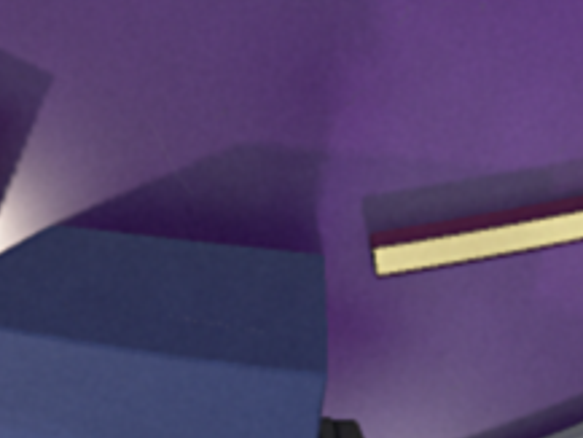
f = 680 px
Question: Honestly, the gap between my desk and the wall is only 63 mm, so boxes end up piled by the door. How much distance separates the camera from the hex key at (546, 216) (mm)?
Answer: 126 mm

